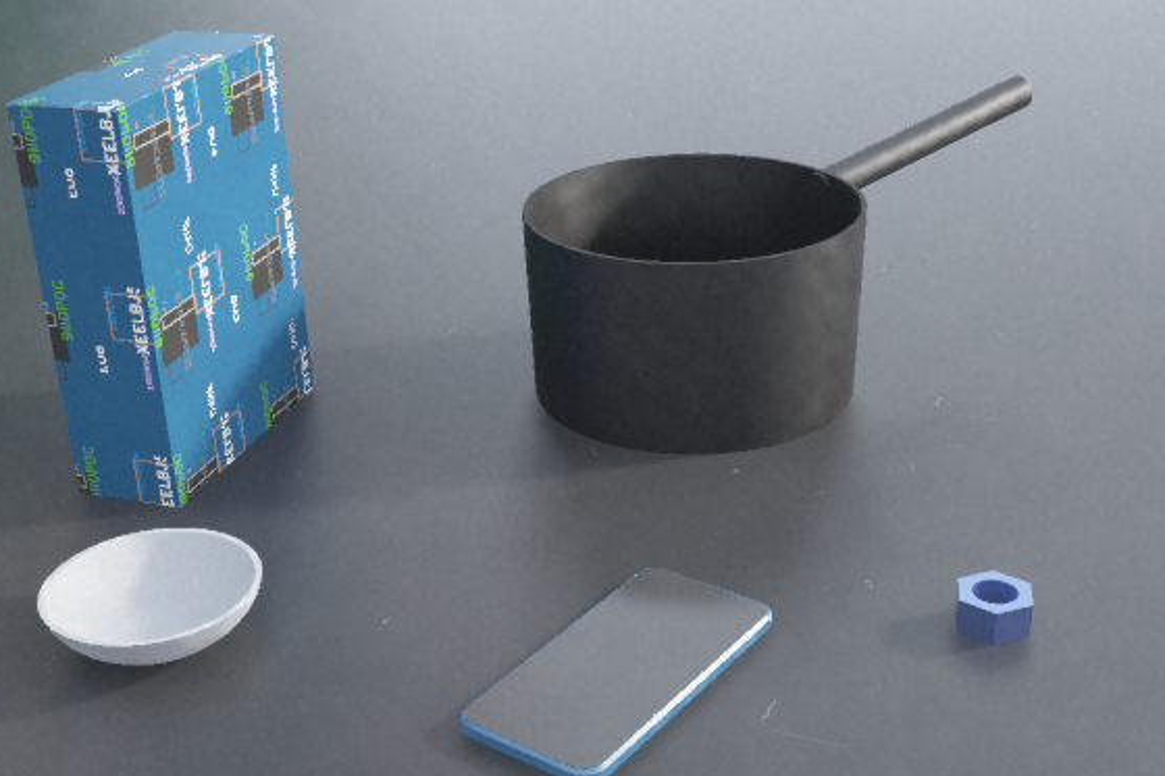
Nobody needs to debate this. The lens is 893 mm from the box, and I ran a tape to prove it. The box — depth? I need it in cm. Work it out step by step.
Depth ≈ 89.3 cm (as stated)
Answer: 89.3 cm
